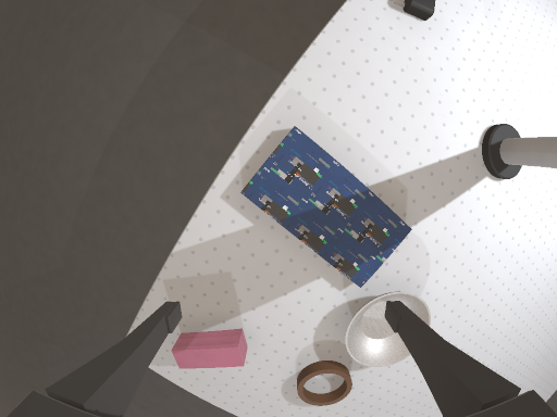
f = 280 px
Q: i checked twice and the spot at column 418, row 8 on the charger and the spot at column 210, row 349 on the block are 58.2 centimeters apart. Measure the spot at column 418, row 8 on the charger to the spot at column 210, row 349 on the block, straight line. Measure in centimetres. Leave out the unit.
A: 58.2
